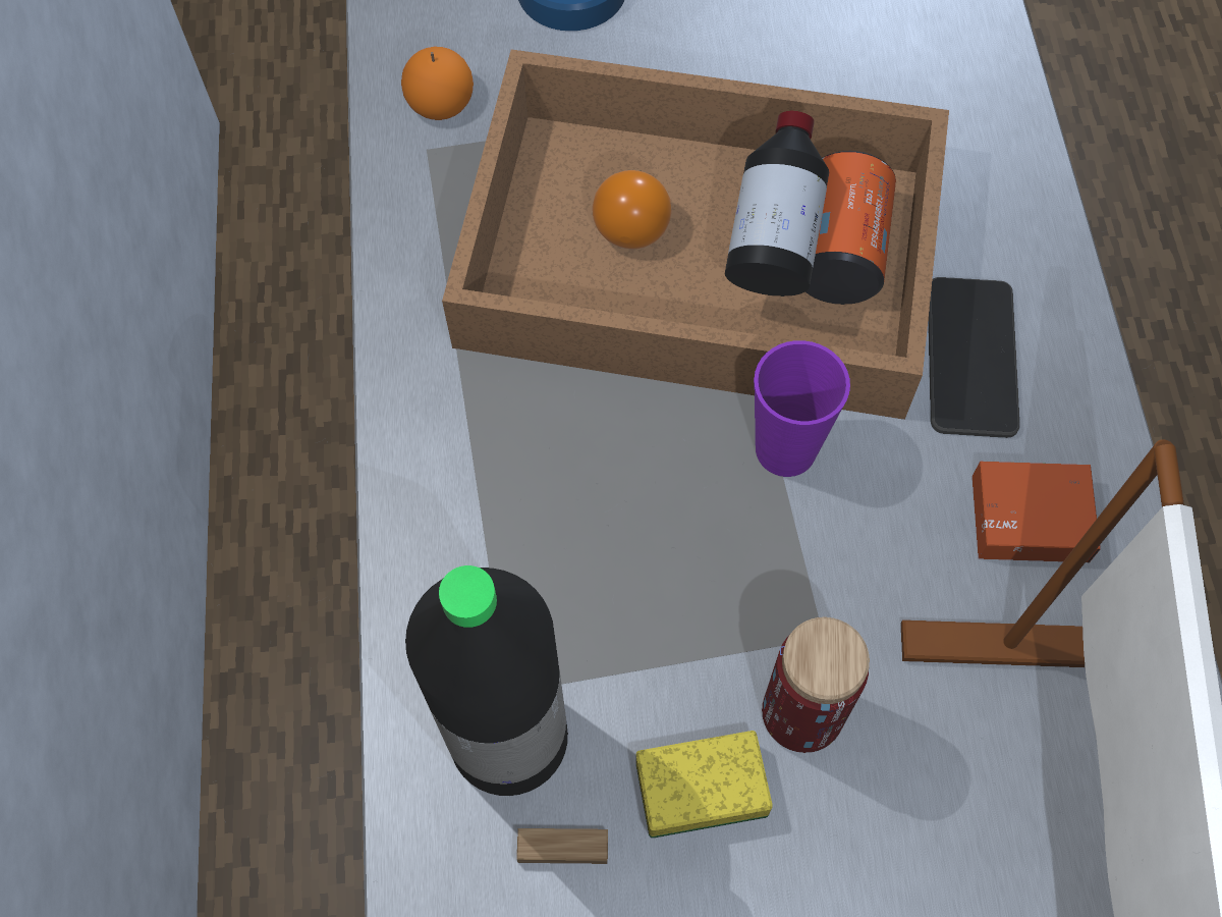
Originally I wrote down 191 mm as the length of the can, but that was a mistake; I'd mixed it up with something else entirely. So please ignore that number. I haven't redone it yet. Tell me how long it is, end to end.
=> 126 mm
